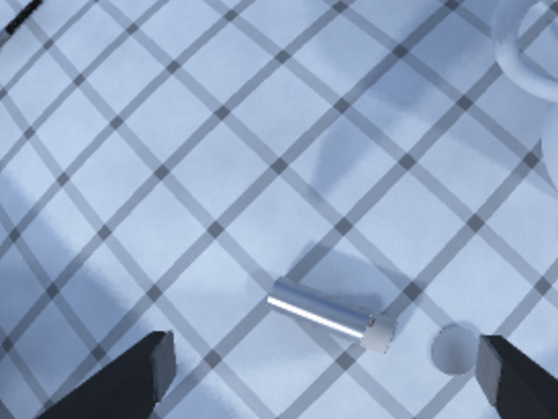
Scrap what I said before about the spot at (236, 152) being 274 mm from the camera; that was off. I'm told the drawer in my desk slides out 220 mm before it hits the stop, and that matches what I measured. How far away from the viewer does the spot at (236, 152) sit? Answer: 232 mm
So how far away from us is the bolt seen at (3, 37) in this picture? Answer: 272 mm
